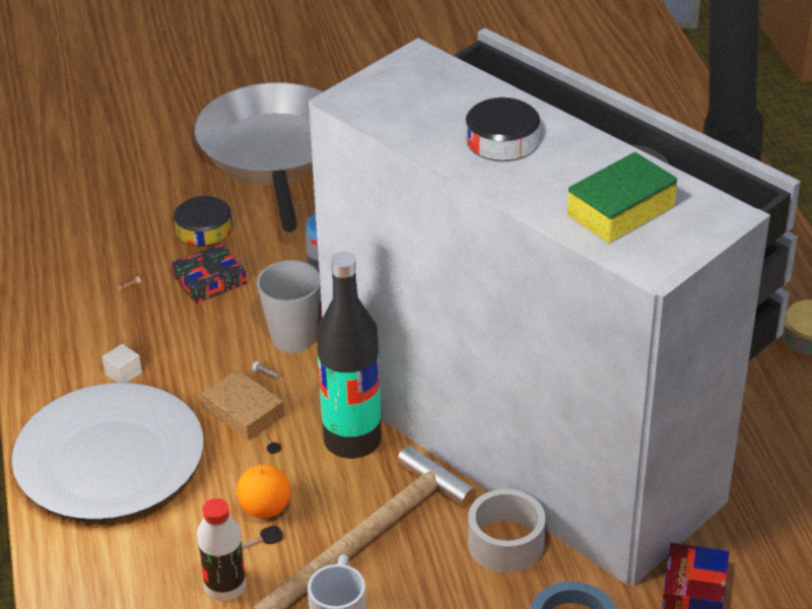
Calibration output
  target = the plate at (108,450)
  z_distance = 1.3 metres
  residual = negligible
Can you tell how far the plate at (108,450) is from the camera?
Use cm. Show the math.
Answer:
Depth = 130.0 cm (as stated)
Answer: 130.0 cm
